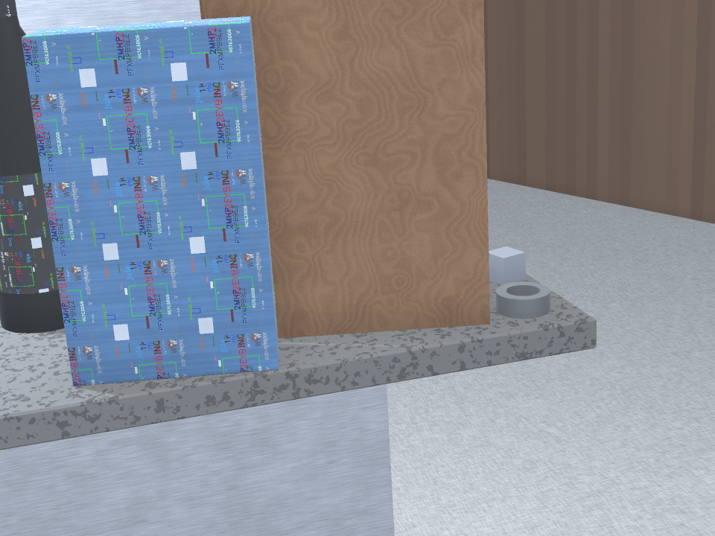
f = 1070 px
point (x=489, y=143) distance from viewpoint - 219.8 inches
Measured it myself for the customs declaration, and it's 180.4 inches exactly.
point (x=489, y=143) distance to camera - 180.4 inches
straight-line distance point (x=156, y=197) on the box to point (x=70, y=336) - 4.5 inches
